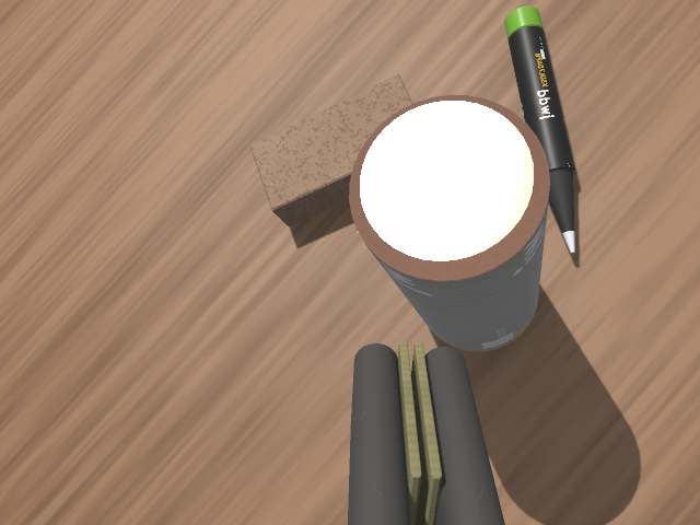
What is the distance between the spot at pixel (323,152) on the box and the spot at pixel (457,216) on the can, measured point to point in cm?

15.2 centimeters.

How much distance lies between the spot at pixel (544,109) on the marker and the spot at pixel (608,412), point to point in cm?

13.6 centimeters.

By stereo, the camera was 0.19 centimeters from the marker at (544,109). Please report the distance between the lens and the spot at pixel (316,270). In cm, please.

31 centimeters.

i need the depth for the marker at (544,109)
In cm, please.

It looks closer to 28.5 centimeters, so I'd double-check that 0.19 centimeters.

